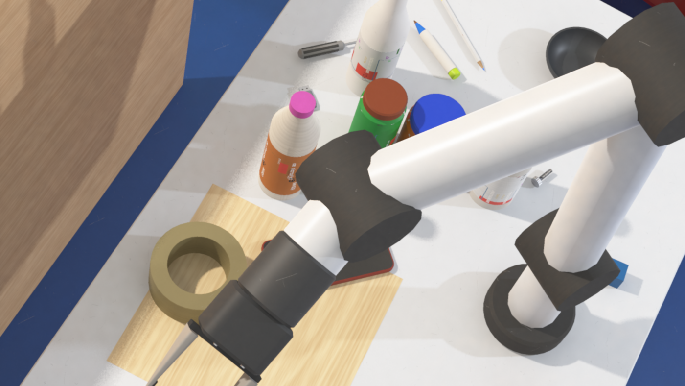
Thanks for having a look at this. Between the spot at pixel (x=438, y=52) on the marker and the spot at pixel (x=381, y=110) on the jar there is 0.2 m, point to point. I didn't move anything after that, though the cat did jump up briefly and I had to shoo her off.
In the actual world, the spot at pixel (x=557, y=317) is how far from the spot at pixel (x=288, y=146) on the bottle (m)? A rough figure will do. 0.4 m
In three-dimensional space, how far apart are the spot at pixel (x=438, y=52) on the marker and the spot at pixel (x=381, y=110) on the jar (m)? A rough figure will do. 0.2 m
